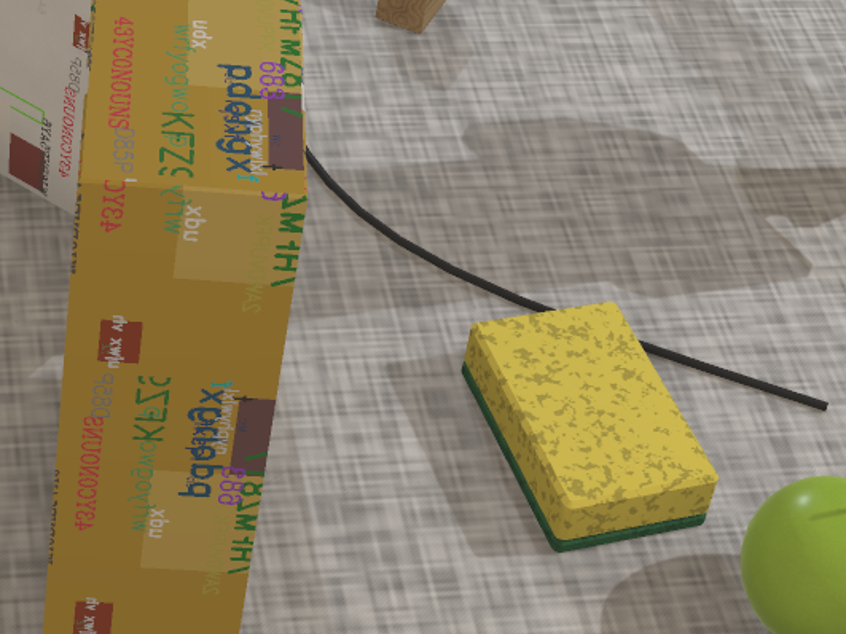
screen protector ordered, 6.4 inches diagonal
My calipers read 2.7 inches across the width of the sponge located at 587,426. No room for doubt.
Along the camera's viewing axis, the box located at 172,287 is 25.1 inches out.
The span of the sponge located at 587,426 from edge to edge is 2.7 inches.
